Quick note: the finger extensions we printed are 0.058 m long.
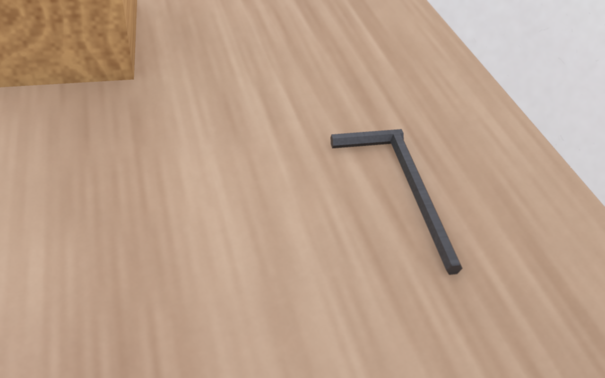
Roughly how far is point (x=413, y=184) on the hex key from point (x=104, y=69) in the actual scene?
0.123 m
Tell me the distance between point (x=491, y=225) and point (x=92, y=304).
0.115 m
